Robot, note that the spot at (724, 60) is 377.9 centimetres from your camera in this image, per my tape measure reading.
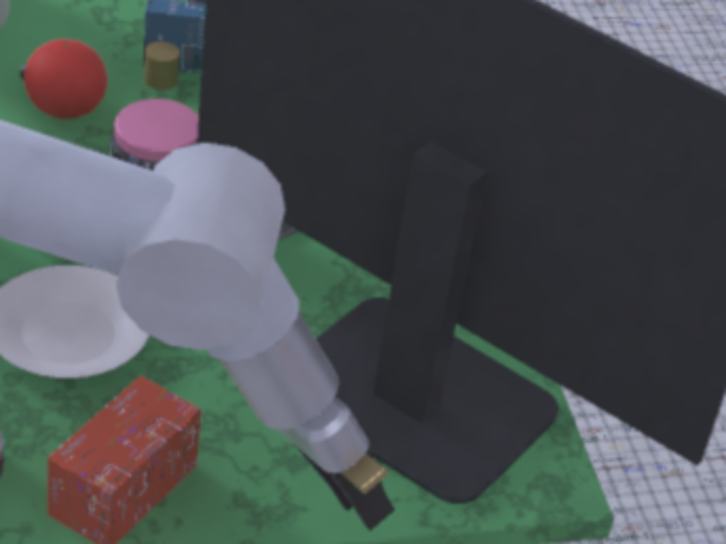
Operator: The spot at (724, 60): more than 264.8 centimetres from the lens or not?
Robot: yes
